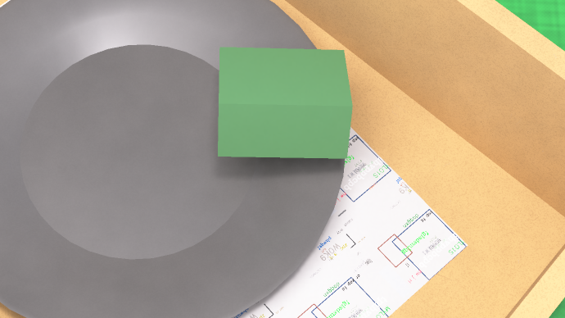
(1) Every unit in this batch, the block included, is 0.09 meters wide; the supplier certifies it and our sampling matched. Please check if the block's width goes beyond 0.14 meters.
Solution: no
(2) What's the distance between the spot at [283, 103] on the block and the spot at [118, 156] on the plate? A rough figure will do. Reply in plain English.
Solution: 0.15 meters
